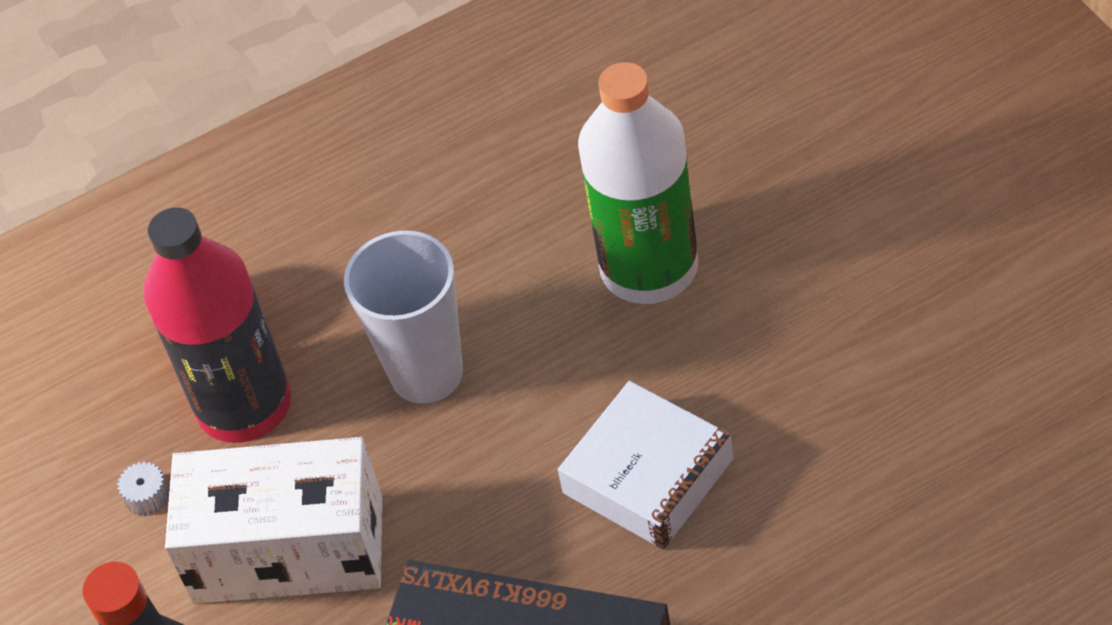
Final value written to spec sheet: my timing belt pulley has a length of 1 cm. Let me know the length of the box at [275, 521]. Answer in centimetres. 14 cm
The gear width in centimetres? 3 cm
